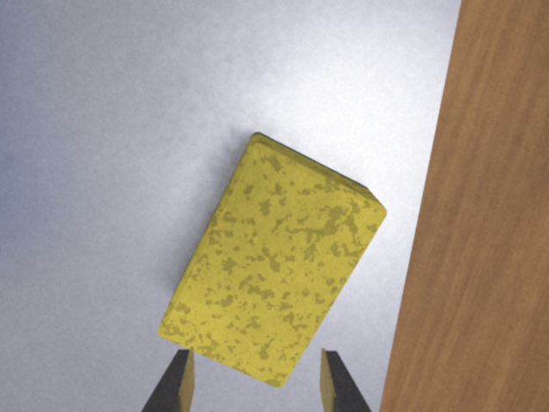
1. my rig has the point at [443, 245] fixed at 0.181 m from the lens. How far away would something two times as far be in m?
0.362 m
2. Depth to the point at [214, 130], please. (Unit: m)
0.168 m
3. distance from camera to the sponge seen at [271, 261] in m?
0.15 m
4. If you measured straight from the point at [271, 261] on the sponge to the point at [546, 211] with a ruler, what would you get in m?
0.108 m
